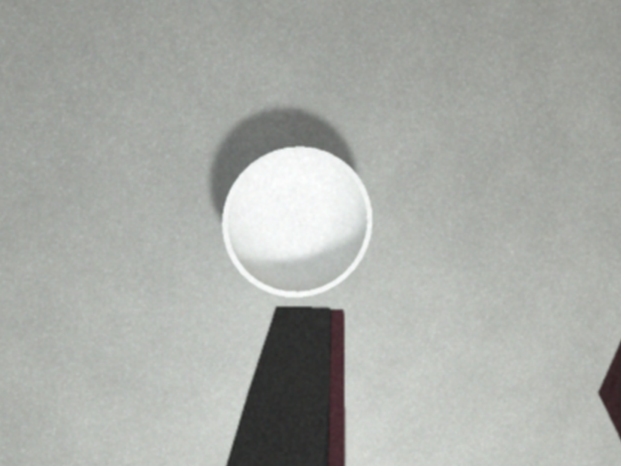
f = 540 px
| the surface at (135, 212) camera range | 37.4 cm |
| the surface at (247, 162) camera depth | 38.2 cm |
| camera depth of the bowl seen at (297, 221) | 39.2 cm |
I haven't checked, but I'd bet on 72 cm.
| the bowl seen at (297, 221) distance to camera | 39.2 cm |
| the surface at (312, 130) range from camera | 38.7 cm |
